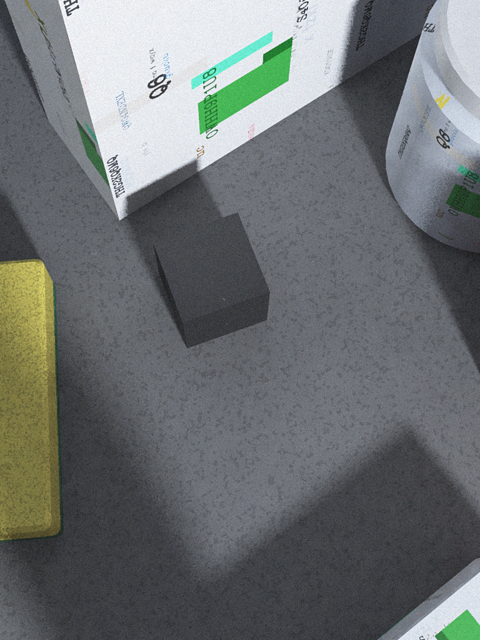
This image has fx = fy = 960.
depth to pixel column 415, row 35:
451 mm
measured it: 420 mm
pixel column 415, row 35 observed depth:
420 mm
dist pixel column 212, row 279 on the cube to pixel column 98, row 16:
110 mm
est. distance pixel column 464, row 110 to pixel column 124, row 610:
210 mm
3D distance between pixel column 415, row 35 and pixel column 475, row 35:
121 mm
